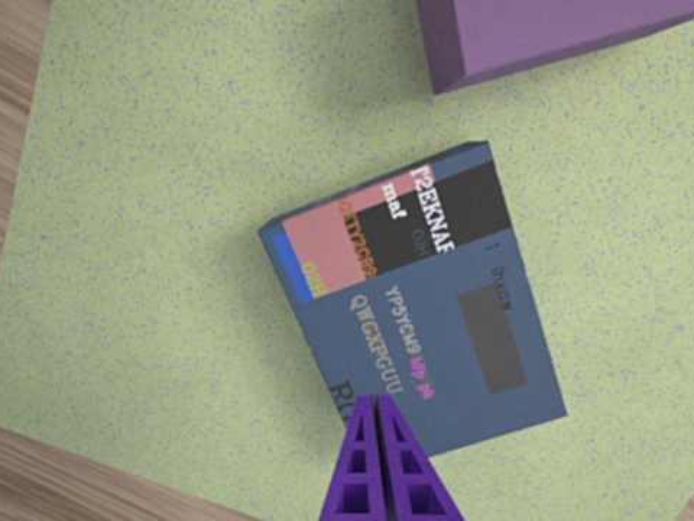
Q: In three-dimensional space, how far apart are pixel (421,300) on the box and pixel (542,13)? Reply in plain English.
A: Measured in 3D, the distance from pixel (421,300) on the box to pixel (542,13) is 0.125 m.
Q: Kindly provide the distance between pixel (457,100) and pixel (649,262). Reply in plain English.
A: The distance from pixel (457,100) to pixel (649,262) is 0.142 m.
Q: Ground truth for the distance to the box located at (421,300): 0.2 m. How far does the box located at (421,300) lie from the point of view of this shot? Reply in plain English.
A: Seen from the camera, the box located at (421,300) lies at a depth of 0.2 m.
